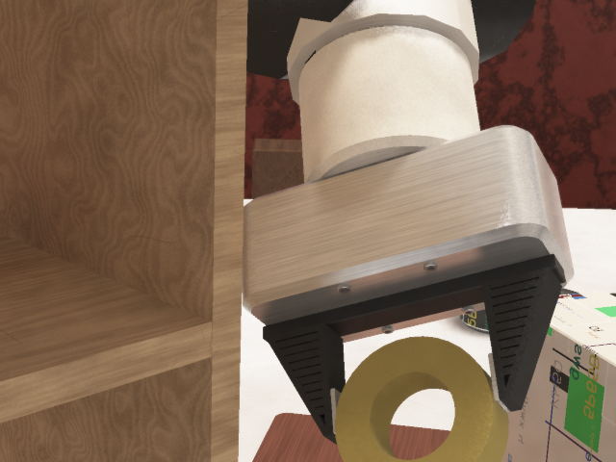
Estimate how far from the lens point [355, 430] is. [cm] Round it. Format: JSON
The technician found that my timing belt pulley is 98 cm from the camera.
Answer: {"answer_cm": 40}
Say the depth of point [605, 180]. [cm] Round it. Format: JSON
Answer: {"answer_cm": 400}
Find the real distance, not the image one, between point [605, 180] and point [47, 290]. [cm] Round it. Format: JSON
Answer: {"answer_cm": 381}
